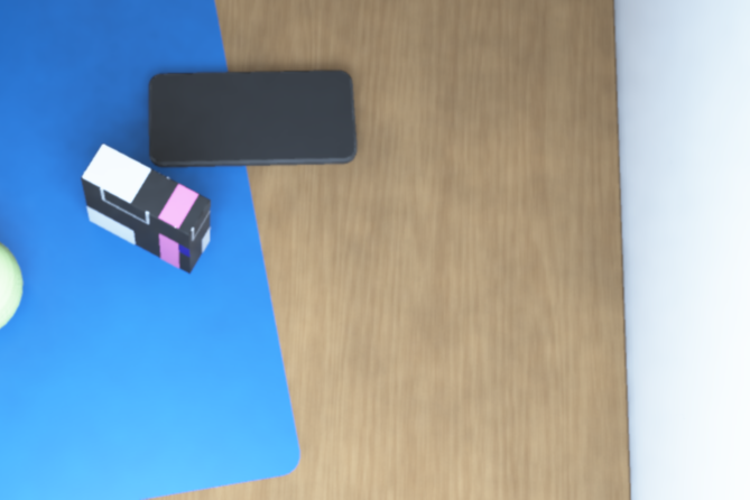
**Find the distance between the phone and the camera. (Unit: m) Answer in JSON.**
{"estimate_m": 0.961}

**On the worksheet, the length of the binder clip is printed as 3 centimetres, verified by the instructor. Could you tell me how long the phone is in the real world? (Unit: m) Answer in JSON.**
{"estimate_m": 0.14}

